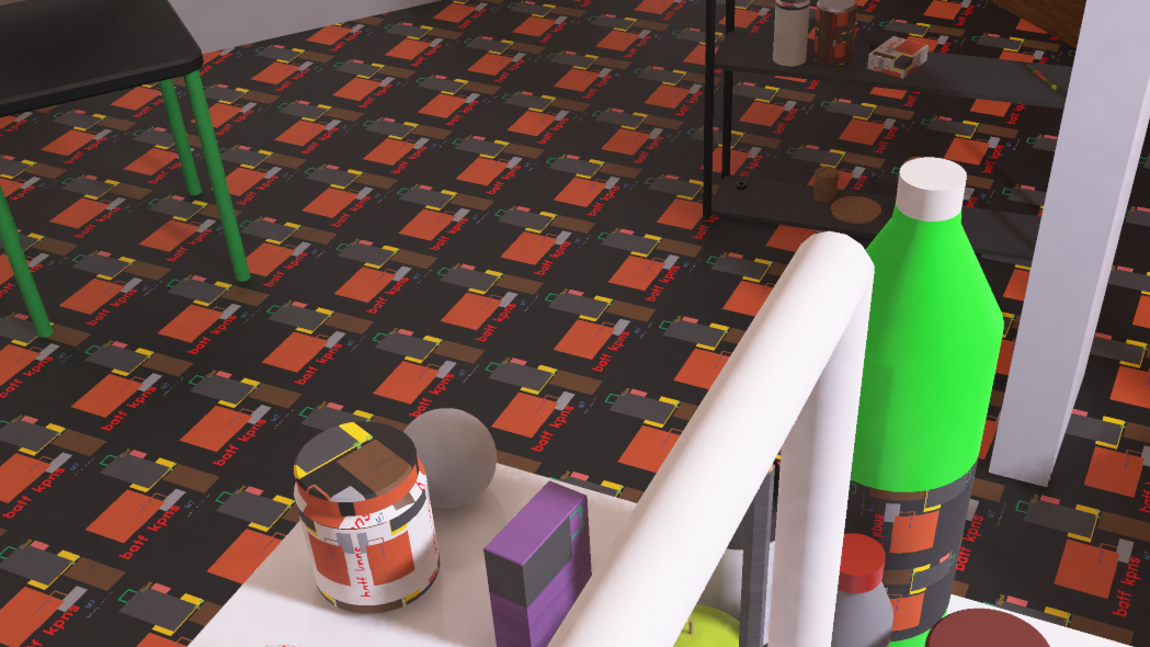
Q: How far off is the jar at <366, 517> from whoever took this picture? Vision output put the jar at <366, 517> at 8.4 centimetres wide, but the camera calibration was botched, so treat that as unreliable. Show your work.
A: Real span ≈ 7.6 cm
Endpoints: (304, 532), (430, 501)
Span in the image = √((430 − 304)² + (532 − 501)²) = 130 px
Focal length ≈ 1360 px
Depth = focal length × real span / span in the image = 1360 × 7.6 / 130 = 79.5 cm
